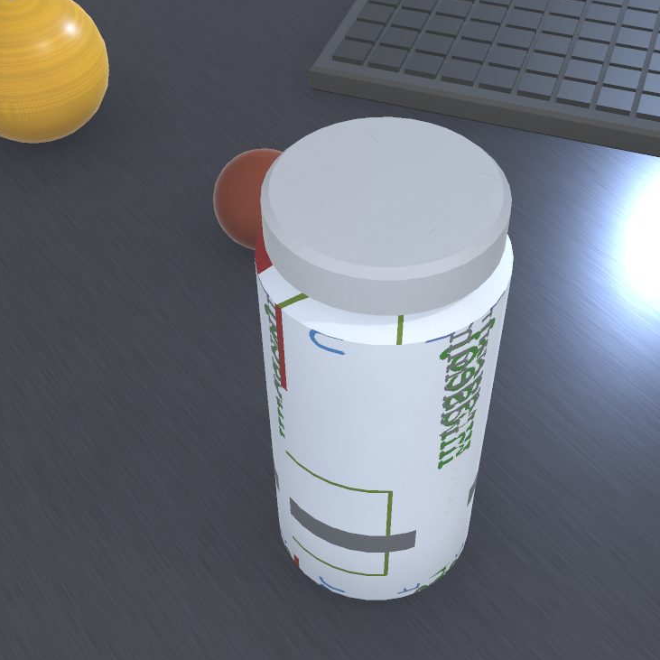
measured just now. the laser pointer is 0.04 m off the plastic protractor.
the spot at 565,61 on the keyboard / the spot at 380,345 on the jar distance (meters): 0.33
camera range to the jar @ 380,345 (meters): 0.23
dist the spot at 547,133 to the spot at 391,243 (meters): 0.29
